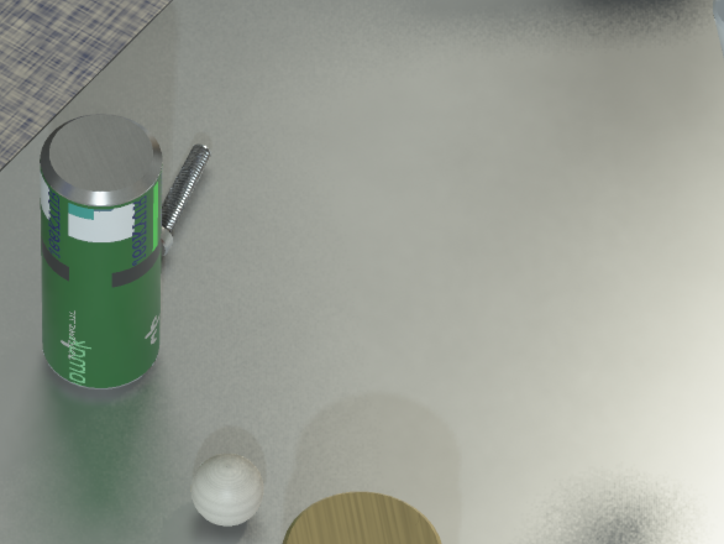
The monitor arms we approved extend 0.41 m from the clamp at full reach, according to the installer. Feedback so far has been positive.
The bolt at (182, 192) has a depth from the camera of 2.24 m.
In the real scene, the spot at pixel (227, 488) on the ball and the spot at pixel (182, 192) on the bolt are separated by 0.19 m, point to point.
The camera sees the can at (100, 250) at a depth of 2.1 m.
